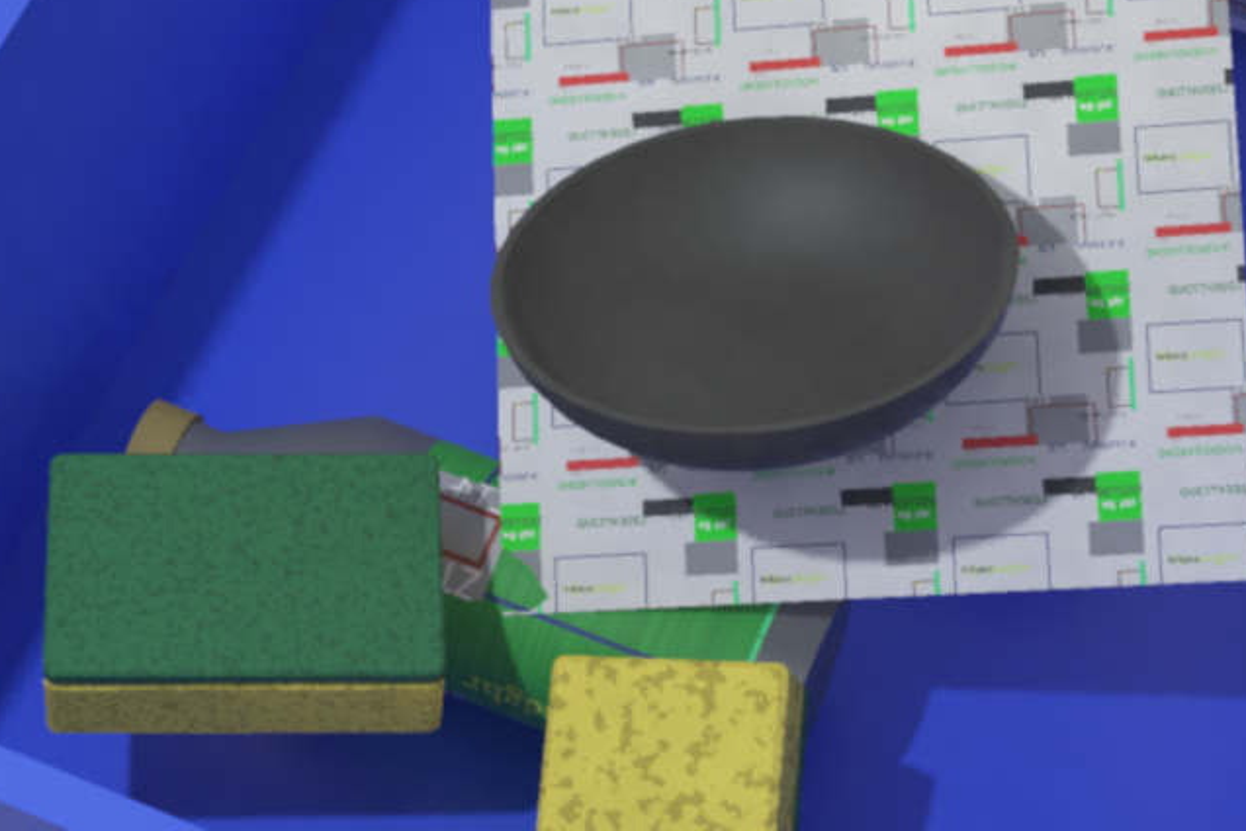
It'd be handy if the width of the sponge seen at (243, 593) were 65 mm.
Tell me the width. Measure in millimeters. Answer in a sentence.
My estimate is 75 mm.
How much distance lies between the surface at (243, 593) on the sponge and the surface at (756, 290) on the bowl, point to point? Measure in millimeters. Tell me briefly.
Roughly 167 mm.
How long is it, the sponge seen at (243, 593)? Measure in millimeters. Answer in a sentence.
It comes to about 106 mm.
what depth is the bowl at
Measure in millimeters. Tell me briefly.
Depth: 1140 mm.
